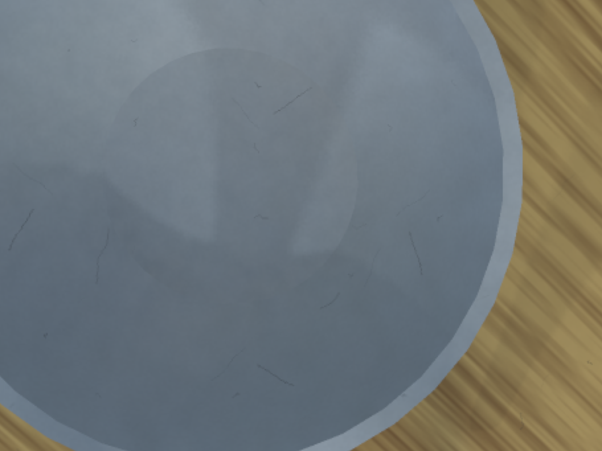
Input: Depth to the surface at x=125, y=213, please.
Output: About 131 millimeters
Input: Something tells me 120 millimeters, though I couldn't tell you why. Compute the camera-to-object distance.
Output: About 131 millimeters
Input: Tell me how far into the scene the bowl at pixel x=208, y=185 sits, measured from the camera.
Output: About 131 millimeters
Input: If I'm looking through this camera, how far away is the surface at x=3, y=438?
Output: About 139 millimeters
